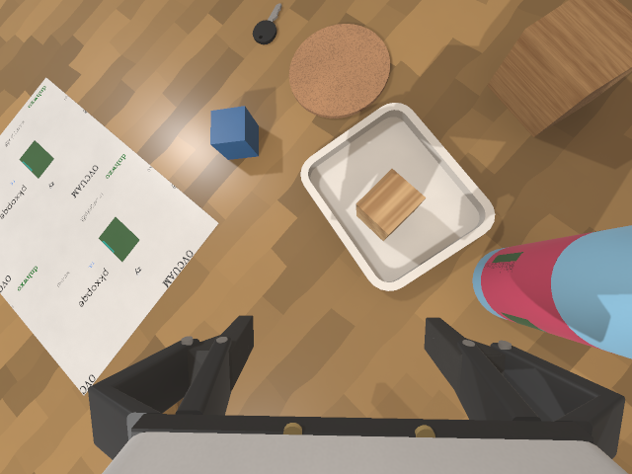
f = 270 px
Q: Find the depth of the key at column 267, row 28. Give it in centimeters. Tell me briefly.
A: 27.4 centimetres from the camera.
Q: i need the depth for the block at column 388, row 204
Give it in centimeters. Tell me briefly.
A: Roughly 18.9 centimetres from the viewpoint.
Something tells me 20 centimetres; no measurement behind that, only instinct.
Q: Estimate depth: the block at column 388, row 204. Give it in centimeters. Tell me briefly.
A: The block at column 388, row 204 sits about 18.9 centimetres away.
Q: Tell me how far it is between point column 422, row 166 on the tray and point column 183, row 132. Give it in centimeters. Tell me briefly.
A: The distance is about 24 centimetres.
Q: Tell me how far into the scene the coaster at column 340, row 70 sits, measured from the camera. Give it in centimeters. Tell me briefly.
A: That's 25.4 centimetres.
